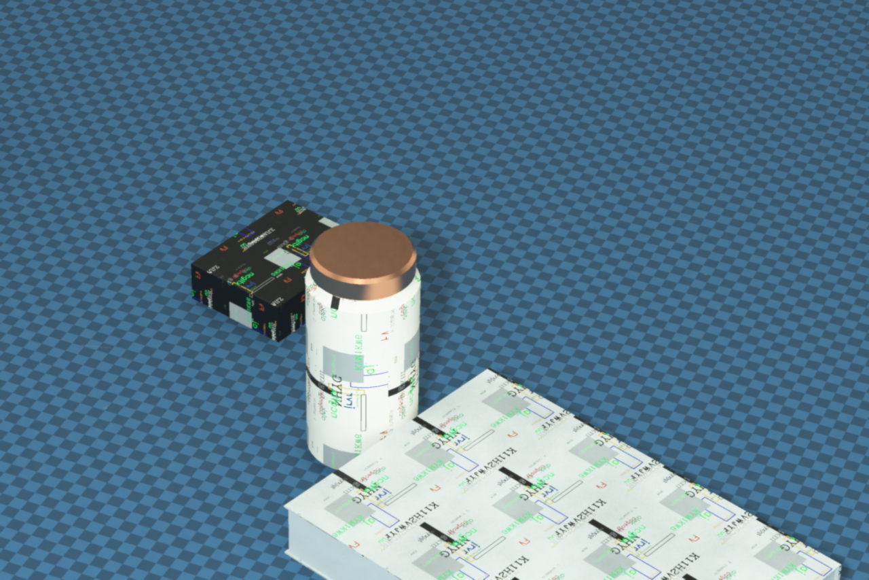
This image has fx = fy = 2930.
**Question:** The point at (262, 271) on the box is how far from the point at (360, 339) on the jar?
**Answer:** ~19 cm

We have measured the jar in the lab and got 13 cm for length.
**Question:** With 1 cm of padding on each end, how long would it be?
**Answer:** That comes to 15 cm.

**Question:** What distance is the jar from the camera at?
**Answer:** Depth: 159 cm.

